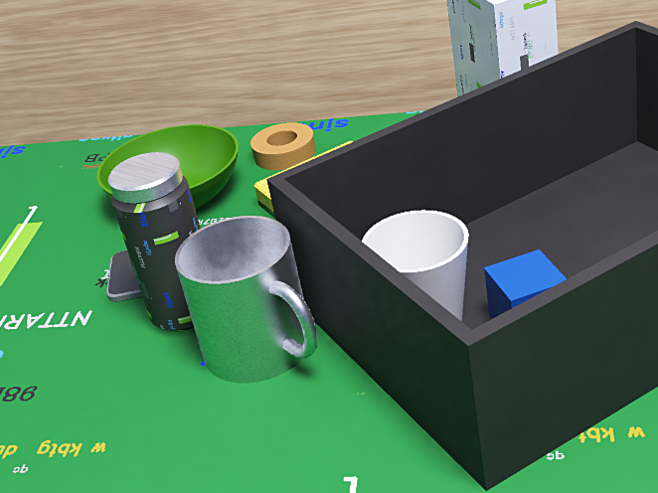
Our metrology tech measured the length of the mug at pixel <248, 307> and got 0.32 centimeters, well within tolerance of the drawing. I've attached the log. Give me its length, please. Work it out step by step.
0.32 centimeters can't be right, so I'll go by the picture.
Distance ≈ 79.5 cm
Edges: (223, 220), (270, 378)
Apparent span = sqrt((270 - 223)^2 + (378 - 220)^2) = 165 px
Focal length ≈ 1040 px
Physical span = distance * apparent span / focal length = 79.5 * 165 / 1040 = 12.6 cm
